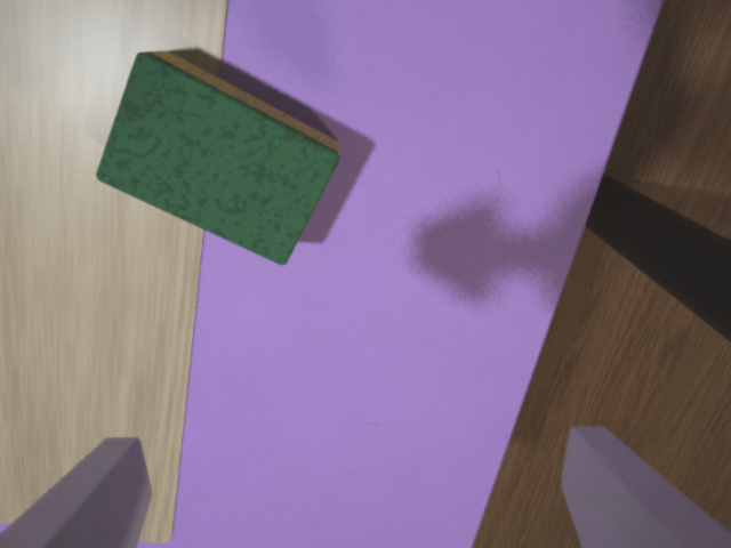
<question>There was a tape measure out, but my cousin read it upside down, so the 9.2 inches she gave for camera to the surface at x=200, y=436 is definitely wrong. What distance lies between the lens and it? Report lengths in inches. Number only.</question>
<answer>12.3</answer>
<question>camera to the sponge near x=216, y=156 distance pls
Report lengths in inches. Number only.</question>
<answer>8.5</answer>
